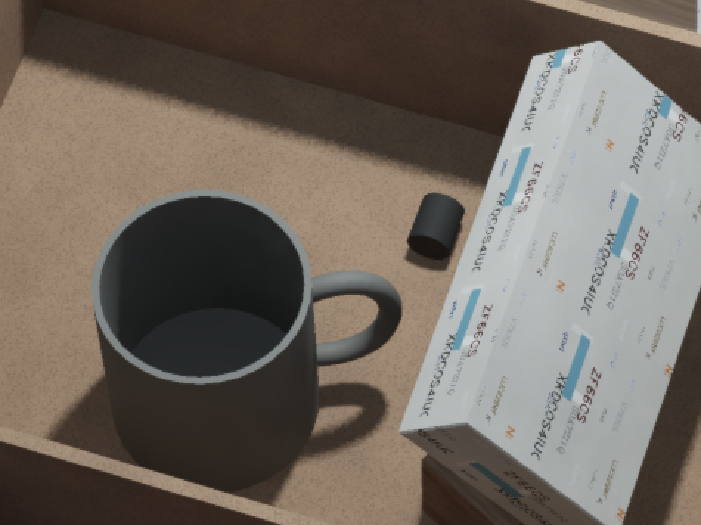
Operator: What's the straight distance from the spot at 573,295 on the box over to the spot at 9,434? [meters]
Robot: 0.23 m.
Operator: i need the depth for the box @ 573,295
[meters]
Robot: 1.62 m.
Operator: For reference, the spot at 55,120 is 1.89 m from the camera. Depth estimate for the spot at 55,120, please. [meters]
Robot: 1.89 m.
